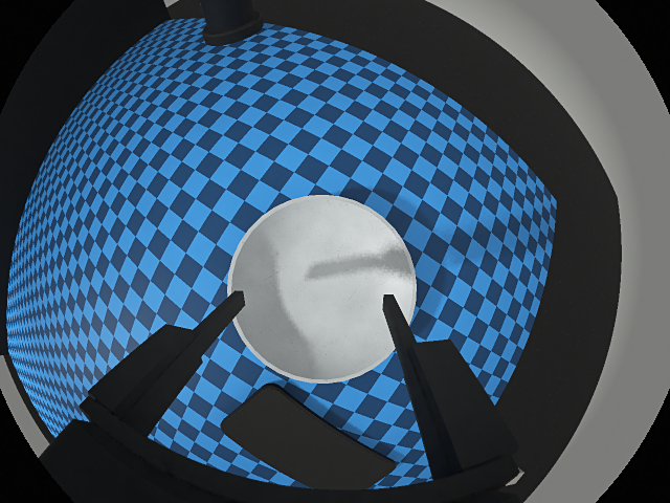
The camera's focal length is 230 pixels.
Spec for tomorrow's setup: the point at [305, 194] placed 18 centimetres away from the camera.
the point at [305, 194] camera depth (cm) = 17
